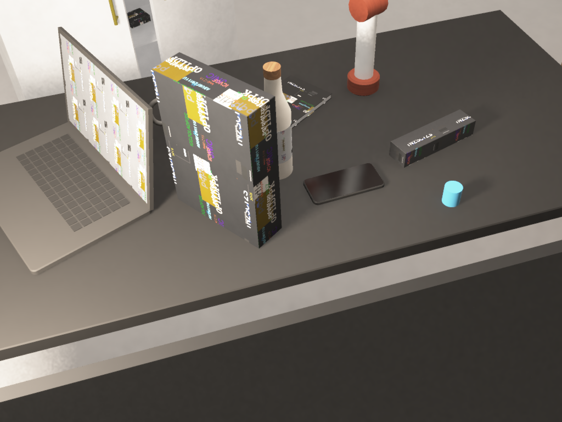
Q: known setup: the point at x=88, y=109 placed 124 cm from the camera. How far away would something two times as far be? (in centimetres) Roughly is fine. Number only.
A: 248
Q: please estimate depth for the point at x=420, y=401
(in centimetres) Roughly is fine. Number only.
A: 111
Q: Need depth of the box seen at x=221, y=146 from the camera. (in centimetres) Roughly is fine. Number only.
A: 99
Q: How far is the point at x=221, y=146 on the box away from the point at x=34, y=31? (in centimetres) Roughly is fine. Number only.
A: 135
